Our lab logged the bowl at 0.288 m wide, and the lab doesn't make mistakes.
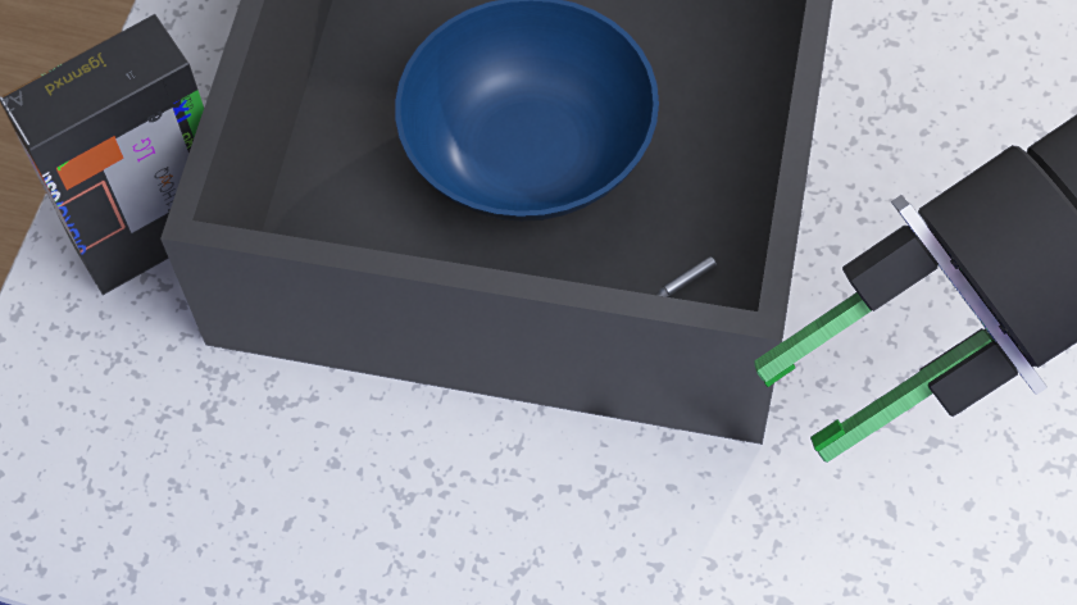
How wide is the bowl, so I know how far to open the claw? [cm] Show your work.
Actual span = 28.8 cm (as stated)
So the width is 28.8 cm.
